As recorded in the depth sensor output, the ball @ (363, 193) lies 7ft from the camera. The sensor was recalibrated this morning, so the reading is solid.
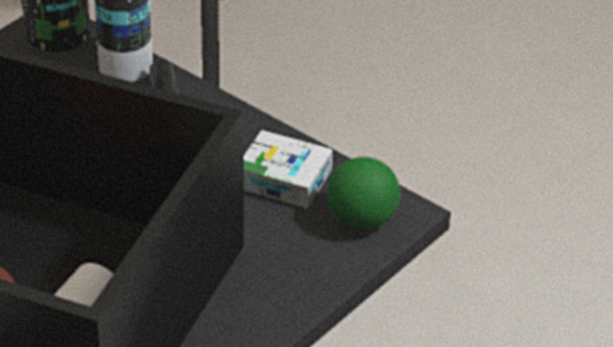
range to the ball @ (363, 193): 7ft.
